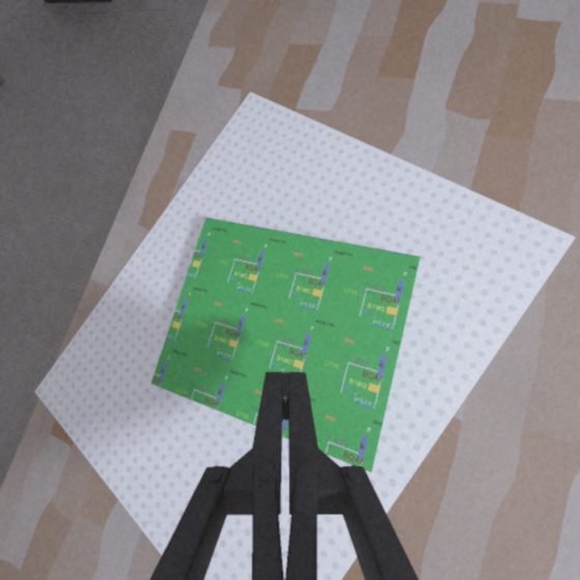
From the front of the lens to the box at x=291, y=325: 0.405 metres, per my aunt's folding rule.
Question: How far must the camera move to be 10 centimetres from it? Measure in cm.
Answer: 30.5 centimetres

